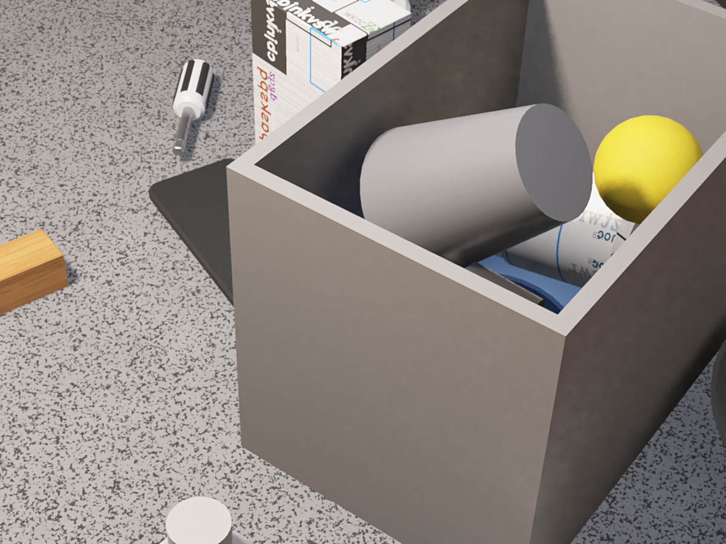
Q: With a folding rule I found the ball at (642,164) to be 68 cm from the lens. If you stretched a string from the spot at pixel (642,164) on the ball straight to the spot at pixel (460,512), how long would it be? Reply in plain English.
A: Measured in 3D, the distance from the spot at pixel (642,164) on the ball to the spot at pixel (460,512) is 19.1 cm.
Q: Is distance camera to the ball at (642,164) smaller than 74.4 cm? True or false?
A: true
